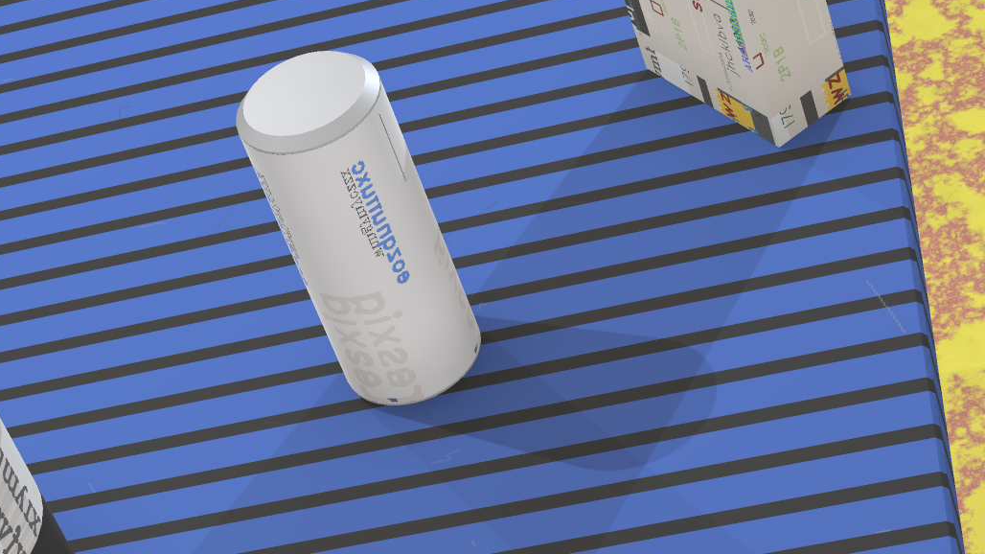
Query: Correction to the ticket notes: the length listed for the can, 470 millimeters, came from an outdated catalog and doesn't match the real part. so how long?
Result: 139 millimeters.
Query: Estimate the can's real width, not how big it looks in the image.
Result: 52 millimeters.
